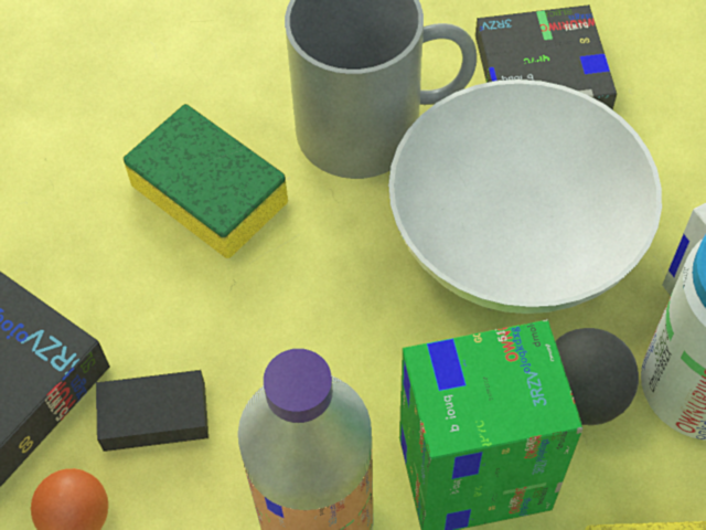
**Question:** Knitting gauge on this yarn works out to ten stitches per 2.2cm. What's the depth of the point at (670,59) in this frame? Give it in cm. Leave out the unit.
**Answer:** 86.1

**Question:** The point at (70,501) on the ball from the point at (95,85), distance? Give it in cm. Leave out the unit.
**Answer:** 32.4

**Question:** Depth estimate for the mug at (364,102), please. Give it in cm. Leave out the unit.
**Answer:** 74.3

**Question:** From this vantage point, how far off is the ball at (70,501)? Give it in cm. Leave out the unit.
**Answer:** 66.1

